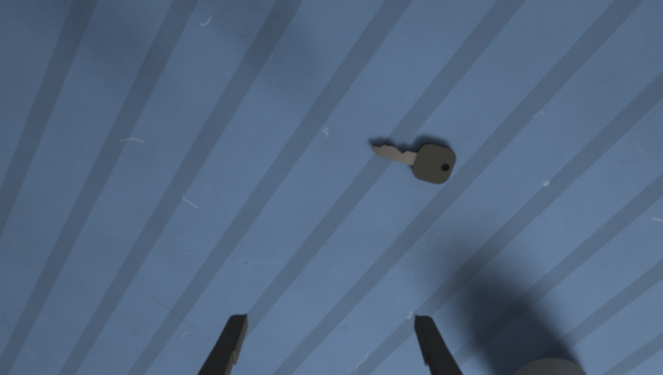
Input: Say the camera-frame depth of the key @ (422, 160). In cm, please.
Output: 18.8 cm
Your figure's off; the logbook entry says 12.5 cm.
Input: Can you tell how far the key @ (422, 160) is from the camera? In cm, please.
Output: 12.5 cm
